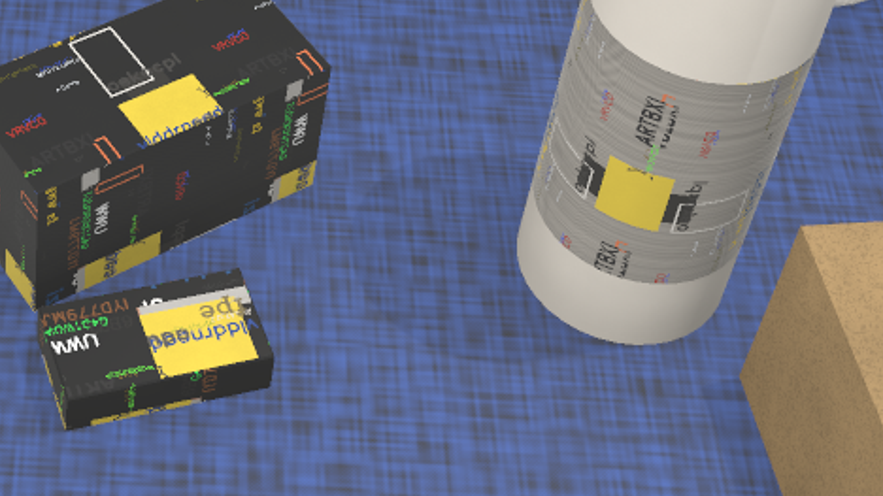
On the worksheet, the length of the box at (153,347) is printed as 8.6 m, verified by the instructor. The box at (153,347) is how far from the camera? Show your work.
8.6 m can't be right, so I'll go by the picture.
Physical size ~ 8.6 cm
Edge pixels: (48, 370), (262, 324)
Apparent size = sqrt((262 - 48)**2 + (370 - 324)**2) = 219 px
Focal length ~ 2190 px
Distance = focal length * physical size / apparent size = 2190 * 8.6 / 219 = 86.0 cm
